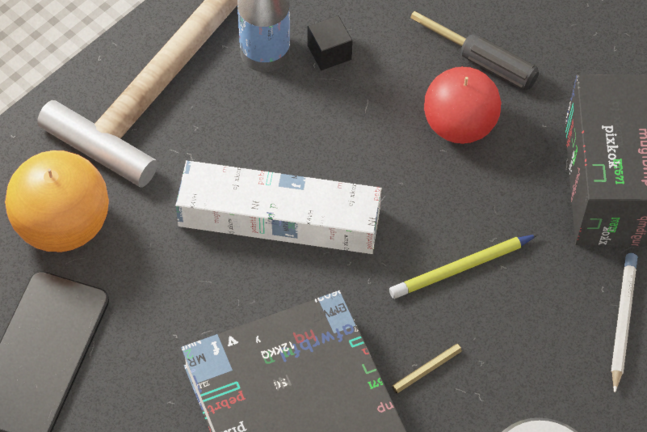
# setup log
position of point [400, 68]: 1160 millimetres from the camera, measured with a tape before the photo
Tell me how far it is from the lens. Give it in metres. 1.16
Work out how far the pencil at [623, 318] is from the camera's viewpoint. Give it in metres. 1.05
